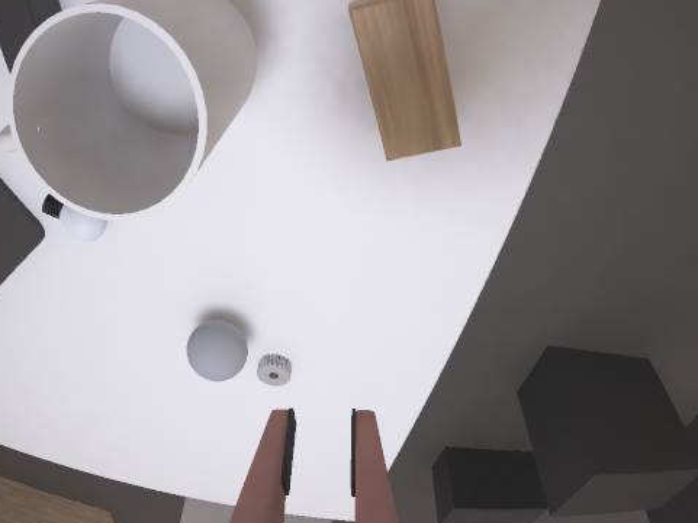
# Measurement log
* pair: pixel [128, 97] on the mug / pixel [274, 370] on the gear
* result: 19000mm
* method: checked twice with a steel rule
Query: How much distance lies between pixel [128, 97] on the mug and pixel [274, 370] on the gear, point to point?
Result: 19000mm can't be right. It looks like about 213mm.
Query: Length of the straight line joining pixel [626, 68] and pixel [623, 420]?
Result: about 952mm
